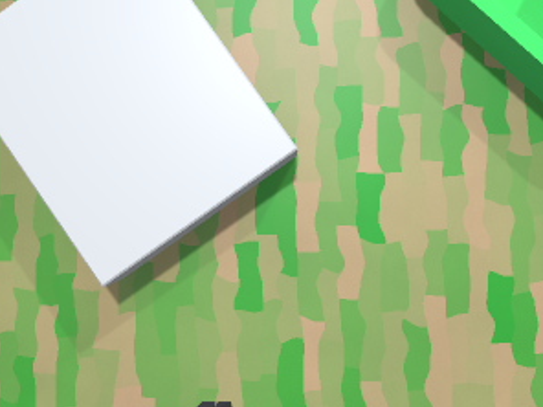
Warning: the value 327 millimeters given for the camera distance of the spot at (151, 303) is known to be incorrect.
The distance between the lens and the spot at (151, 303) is 232 millimeters.
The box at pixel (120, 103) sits 207 millimeters from the camera.
